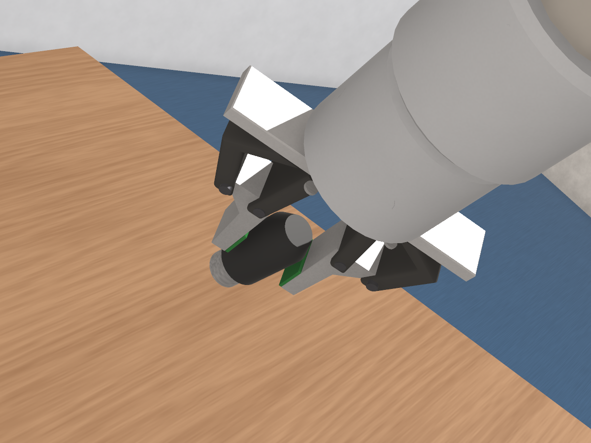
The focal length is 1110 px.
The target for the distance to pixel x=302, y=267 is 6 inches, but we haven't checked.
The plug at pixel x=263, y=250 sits 17 inches from the camera.
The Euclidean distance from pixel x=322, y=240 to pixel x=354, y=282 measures 10 inches.
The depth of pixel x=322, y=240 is 17 inches.
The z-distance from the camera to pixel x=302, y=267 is 17 inches.
